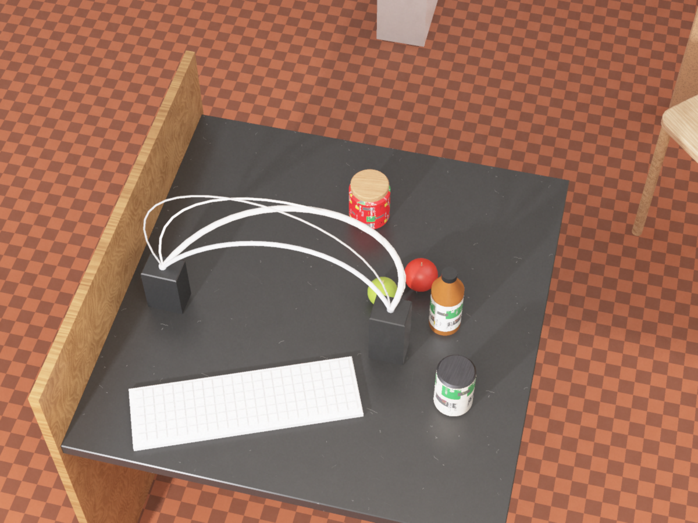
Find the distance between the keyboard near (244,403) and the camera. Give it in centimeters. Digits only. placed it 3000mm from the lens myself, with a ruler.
300
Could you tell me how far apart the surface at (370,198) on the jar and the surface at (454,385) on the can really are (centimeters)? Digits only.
59
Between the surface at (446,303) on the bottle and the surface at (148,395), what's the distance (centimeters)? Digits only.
74
